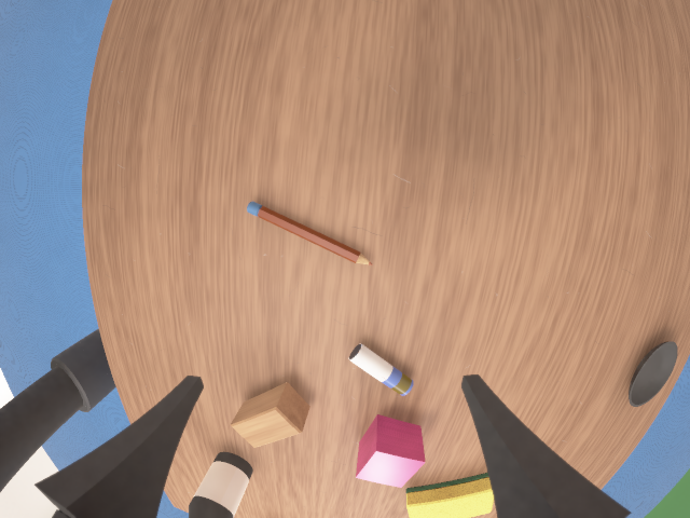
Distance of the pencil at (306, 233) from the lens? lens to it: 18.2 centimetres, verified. 18.2 centimetres
